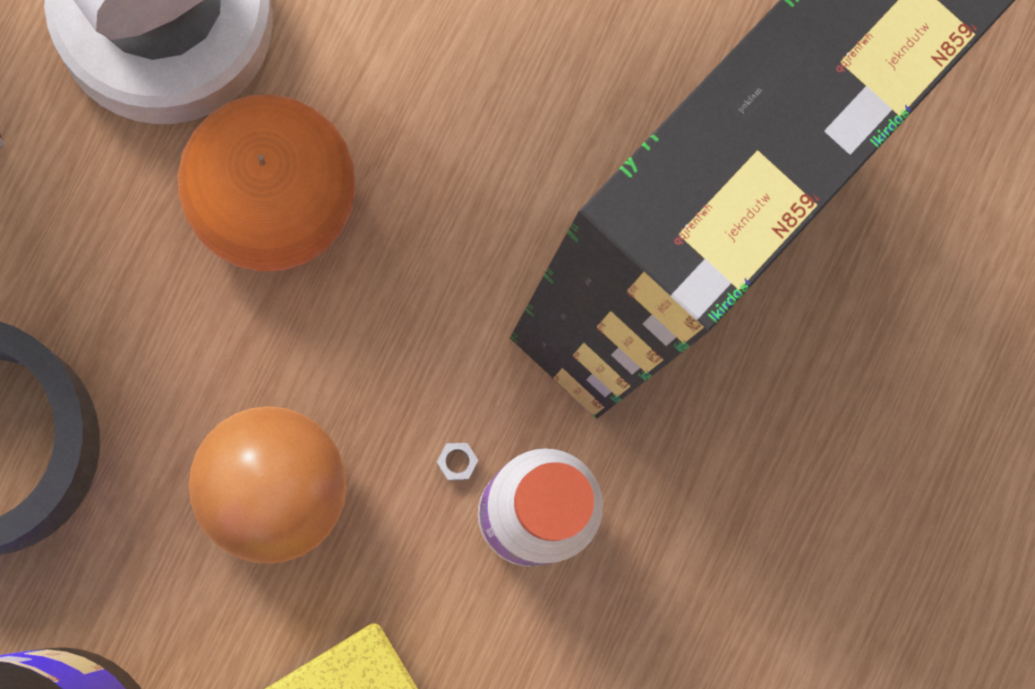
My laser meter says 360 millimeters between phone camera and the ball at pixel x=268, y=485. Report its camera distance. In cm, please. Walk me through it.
Distance = 36.0 cm (from the question)
So the depth is 36.0 cm.
